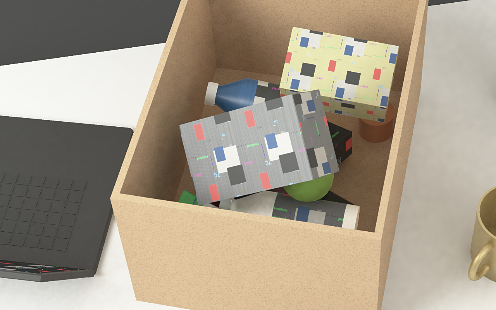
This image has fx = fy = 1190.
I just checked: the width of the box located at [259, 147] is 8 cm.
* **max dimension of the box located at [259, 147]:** 14 cm.
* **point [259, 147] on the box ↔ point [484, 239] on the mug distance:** 25 cm.
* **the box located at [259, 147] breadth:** 8 cm.
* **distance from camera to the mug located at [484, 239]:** 119 cm.
